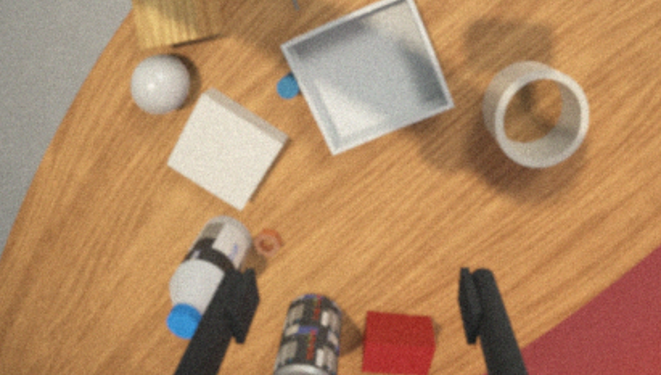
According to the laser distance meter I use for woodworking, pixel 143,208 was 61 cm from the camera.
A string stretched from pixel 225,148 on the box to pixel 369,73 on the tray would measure 19 cm.
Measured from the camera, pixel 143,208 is 61 cm away.
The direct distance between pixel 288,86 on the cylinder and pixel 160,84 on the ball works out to 14 cm.
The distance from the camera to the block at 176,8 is 42 cm.
